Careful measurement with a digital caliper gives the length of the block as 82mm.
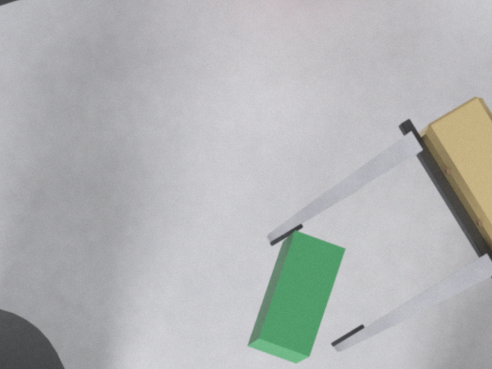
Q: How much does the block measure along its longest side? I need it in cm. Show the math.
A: True size = 8.2 cm, as given
Answer: 8.2 cm
